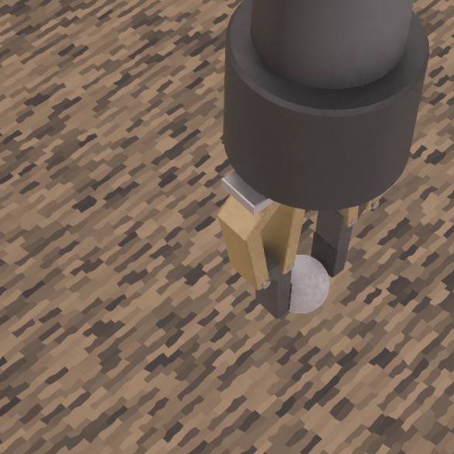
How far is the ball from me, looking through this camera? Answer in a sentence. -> The range from the camera to the ball is 60.1cm.
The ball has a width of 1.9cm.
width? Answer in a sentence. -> The ball measures 1.9cm across.
